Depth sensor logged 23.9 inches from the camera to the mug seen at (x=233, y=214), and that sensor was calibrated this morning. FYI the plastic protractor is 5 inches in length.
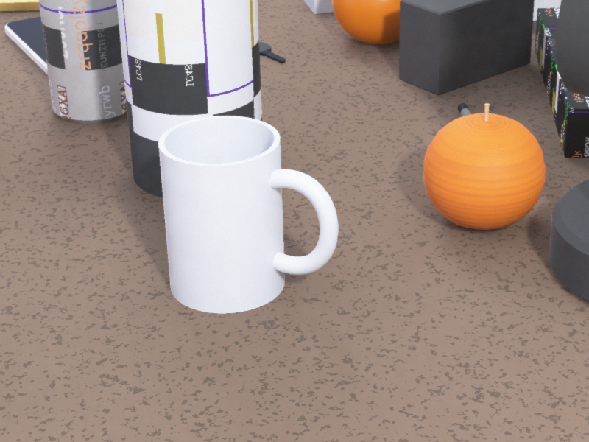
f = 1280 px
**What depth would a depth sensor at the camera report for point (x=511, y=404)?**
Around 22 inches.

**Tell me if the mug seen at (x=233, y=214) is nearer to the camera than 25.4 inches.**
Yep.

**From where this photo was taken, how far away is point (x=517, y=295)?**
Around 25.2 inches.

